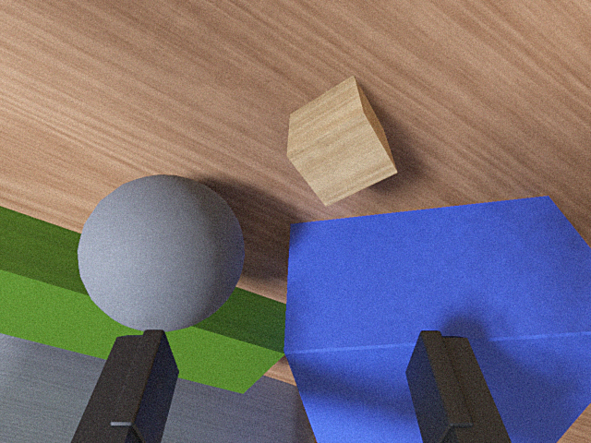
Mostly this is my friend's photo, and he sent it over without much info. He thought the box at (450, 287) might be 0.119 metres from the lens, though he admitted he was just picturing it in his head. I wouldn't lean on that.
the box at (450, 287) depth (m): 0.146
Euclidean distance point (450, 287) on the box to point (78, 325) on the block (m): 0.189
